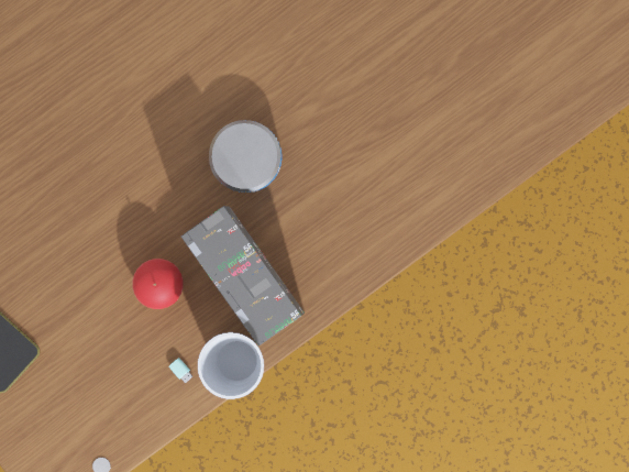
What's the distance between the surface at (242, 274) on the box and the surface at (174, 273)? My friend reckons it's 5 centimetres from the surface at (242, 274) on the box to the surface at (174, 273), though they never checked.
approx 10 centimetres
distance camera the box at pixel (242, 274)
Looks like 269 centimetres.
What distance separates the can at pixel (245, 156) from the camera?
Roughly 275 centimetres.
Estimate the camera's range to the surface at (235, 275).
Estimated at 269 centimetres.
